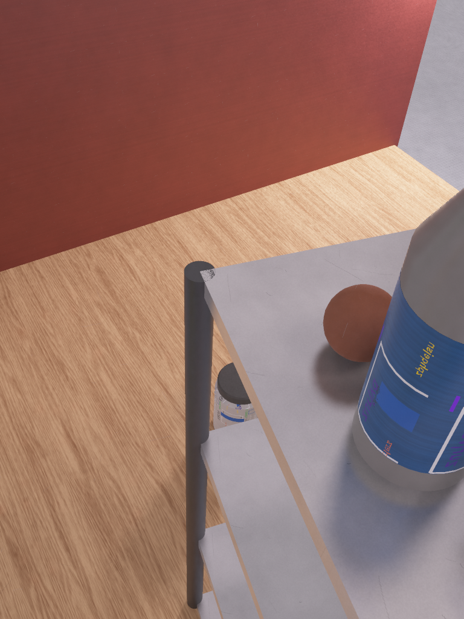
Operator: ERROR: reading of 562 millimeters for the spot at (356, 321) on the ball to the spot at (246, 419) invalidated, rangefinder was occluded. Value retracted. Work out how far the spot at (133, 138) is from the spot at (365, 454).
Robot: About 929 millimeters apart.
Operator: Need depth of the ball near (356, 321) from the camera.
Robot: That's 302 millimeters.
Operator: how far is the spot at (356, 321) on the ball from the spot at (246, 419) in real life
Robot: 579 millimeters or so.
